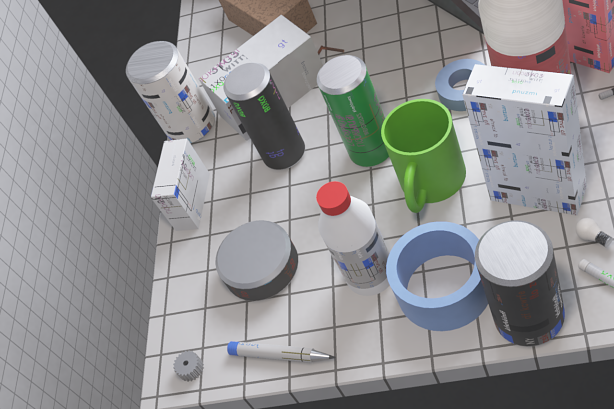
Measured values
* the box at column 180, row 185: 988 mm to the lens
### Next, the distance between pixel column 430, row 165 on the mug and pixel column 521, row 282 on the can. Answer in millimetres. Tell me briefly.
Straight line: 195 mm.

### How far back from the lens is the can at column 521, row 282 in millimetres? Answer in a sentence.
The camera is 740 mm from the can at column 521, row 282.

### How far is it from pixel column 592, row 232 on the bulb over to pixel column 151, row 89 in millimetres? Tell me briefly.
It comes to 485 mm.

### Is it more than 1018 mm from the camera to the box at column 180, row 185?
no

